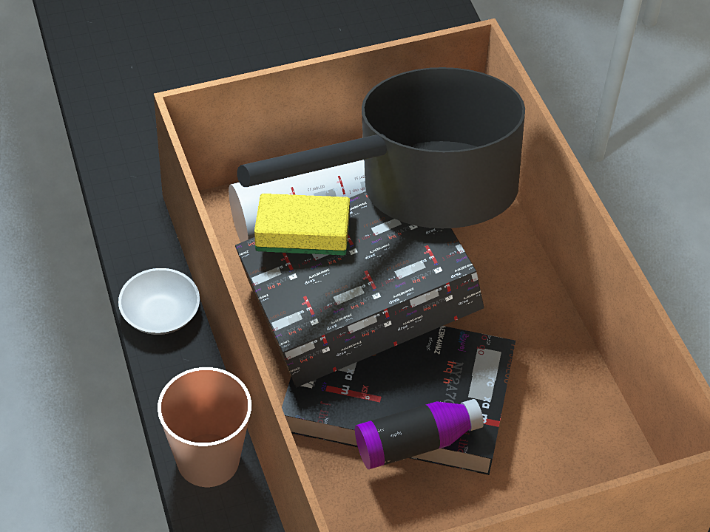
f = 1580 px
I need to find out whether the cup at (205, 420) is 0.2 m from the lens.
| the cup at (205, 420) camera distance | 1.6 m. |
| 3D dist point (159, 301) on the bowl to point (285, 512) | 0.3 m. |
